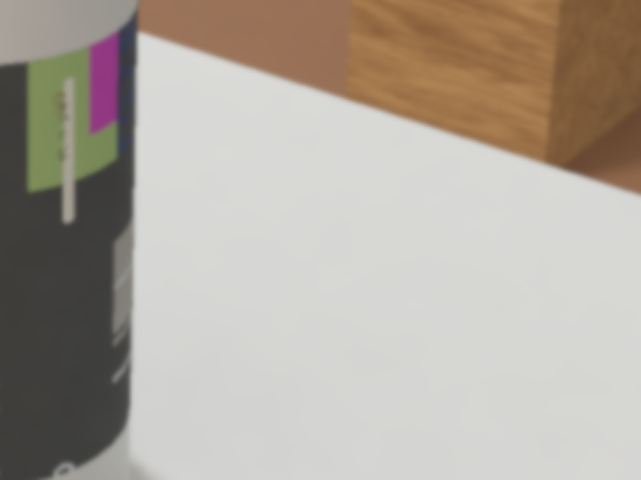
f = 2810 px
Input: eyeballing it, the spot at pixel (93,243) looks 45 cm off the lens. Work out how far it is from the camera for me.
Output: Maybe 44 cm.
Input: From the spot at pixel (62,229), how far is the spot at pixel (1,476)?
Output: About 4 cm apart.
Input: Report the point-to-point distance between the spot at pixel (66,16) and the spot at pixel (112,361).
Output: About 7 cm.
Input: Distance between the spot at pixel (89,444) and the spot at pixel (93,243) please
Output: ~4 cm
